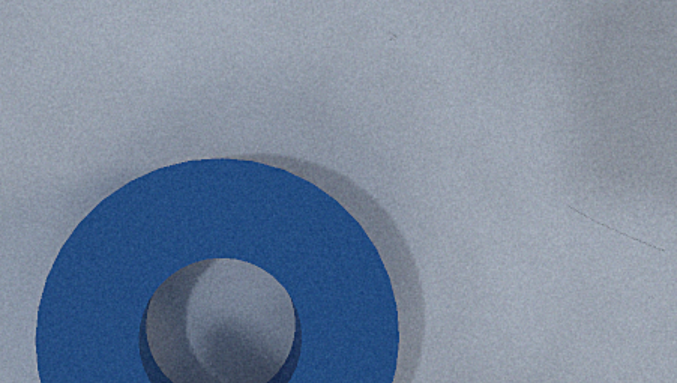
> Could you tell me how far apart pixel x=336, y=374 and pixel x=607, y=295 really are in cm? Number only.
6.8
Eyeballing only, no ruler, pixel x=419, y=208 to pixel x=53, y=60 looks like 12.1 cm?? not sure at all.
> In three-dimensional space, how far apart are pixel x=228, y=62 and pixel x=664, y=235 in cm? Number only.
10.5
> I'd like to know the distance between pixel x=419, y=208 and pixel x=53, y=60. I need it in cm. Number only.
8.4
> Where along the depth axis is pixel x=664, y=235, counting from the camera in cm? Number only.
22.4
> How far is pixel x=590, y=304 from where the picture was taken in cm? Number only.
22.3
